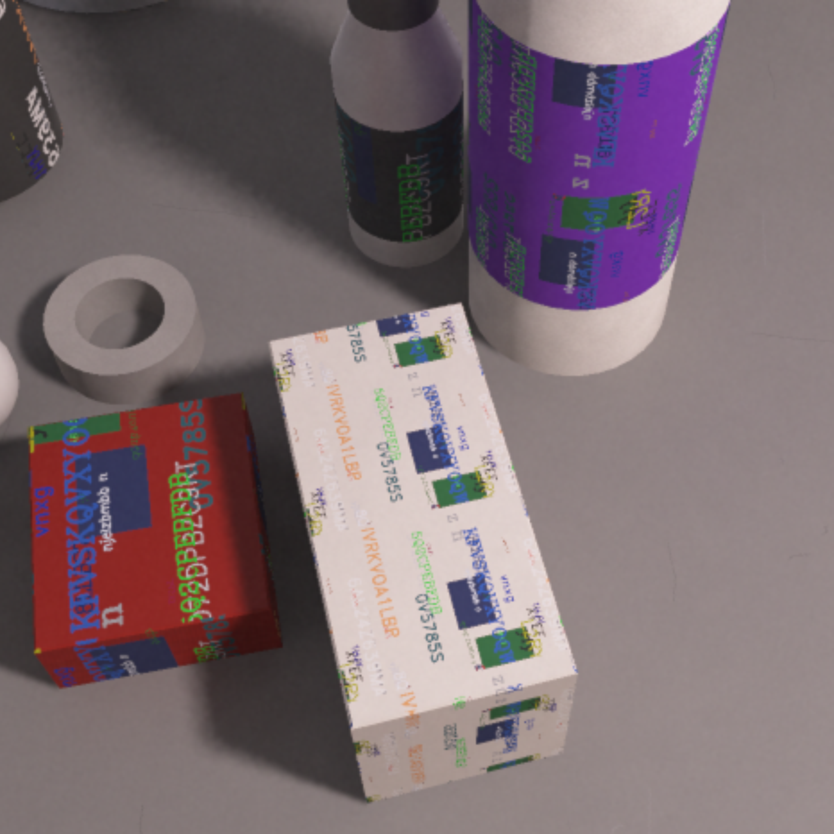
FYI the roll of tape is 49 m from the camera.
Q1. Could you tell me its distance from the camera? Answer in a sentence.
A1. I think there's been a mix-up: it looks like 48.8 cm, not 49 m.

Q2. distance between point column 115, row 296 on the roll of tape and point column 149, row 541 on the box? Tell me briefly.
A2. roughly 11.9 cm

